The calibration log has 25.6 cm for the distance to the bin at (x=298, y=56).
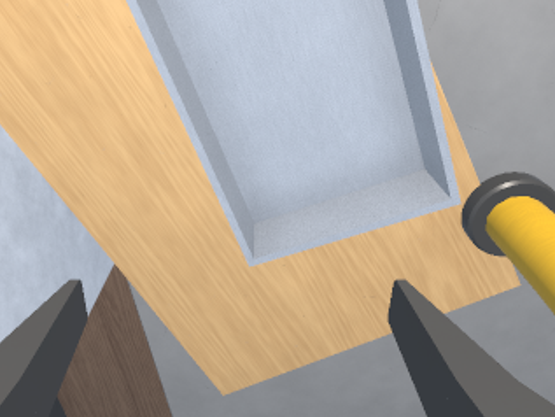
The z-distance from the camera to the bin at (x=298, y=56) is 25.6 cm.
